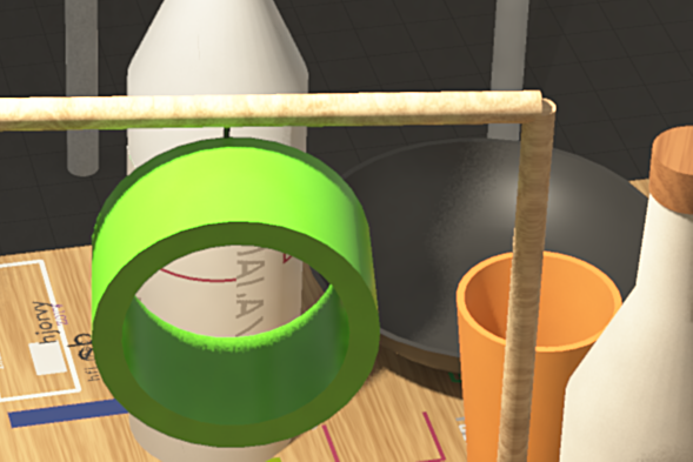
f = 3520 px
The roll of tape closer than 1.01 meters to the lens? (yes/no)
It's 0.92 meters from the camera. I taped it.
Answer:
Yes
